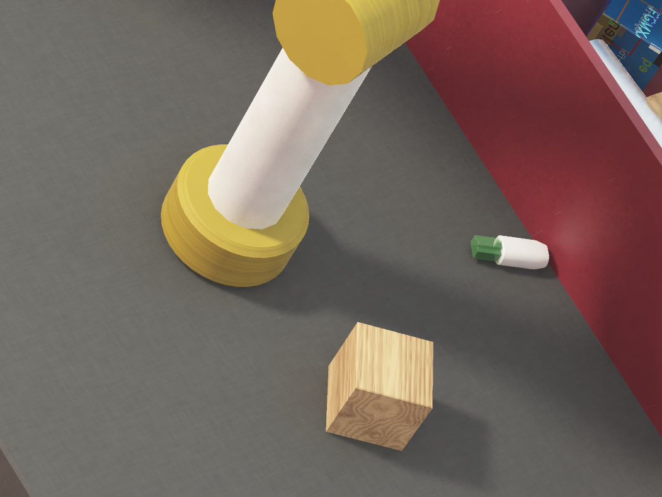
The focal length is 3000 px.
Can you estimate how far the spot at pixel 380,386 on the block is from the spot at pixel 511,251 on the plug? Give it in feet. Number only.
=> 0.6
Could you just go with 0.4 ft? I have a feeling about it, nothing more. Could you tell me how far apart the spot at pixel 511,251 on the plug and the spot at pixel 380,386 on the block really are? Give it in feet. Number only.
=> 0.6
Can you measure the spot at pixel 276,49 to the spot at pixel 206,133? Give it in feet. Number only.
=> 0.3
